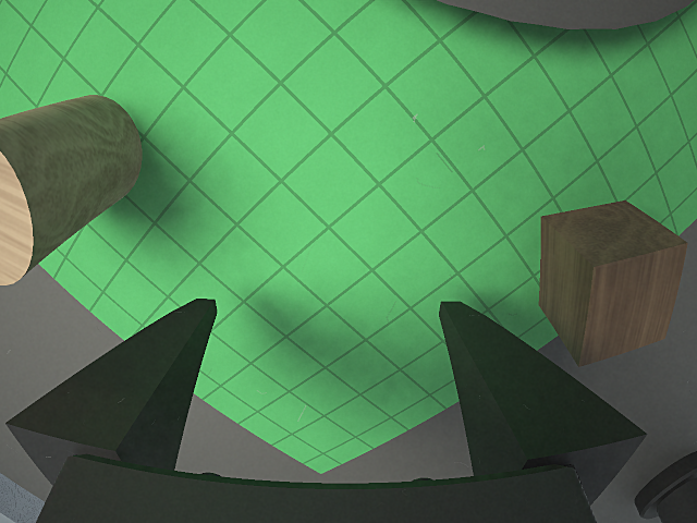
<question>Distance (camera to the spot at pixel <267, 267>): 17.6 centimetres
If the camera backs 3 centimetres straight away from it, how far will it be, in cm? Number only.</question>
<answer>20.6</answer>
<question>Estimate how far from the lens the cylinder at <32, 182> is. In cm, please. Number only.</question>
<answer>8.5</answer>
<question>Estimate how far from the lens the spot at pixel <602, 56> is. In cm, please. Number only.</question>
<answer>13.1</answer>
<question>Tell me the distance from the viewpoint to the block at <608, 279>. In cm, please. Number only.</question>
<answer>12.4</answer>
